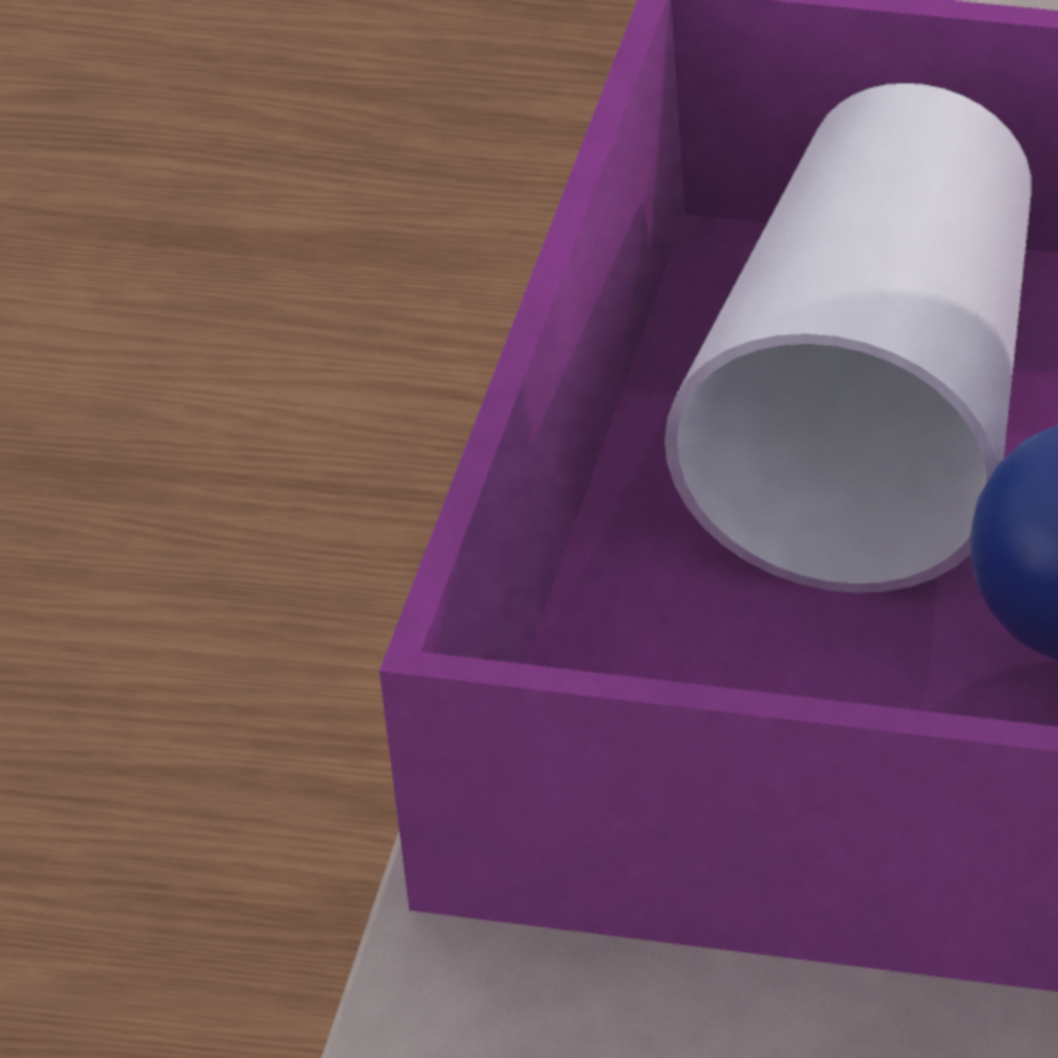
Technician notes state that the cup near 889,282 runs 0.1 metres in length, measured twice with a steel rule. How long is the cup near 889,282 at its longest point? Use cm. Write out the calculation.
Actual size = 10.0 cm (from the question)
So the length is 10.0 cm.
